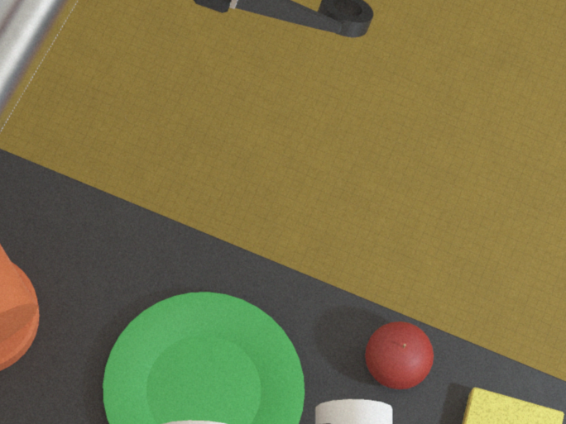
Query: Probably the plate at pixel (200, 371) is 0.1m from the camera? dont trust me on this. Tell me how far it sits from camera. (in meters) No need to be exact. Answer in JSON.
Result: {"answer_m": 2.1}
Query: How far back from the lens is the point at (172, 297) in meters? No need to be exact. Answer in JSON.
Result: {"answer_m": 2.1}
